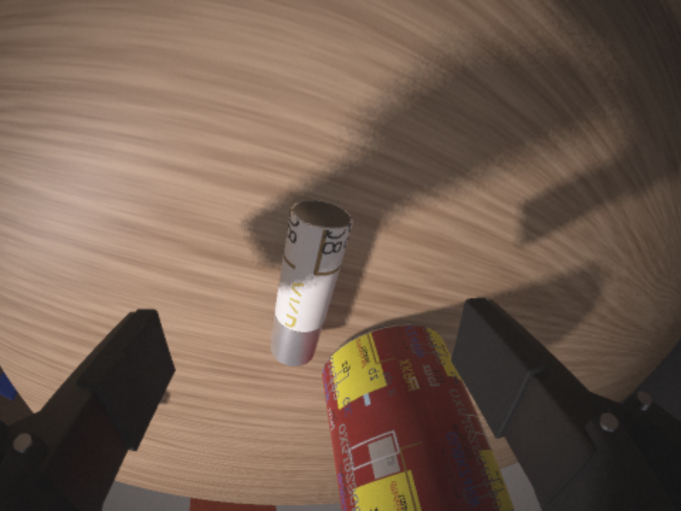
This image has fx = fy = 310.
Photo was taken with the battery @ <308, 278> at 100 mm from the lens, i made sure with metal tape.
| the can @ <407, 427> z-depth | 103 mm |
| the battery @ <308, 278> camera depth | 100 mm |
